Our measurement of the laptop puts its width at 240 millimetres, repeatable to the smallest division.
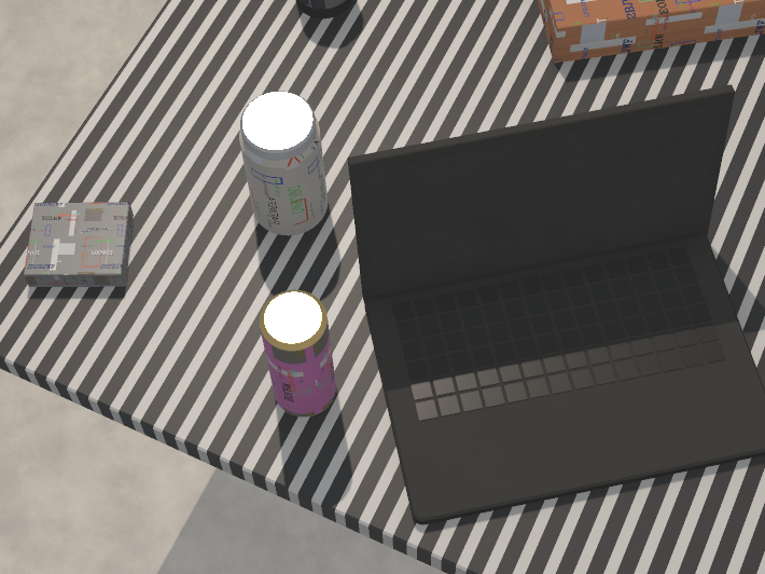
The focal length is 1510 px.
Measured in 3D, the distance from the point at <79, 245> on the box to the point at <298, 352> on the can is 220 millimetres.
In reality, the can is 40 millimetres wide.
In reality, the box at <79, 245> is 71 millimetres wide.
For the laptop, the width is 240 millimetres.
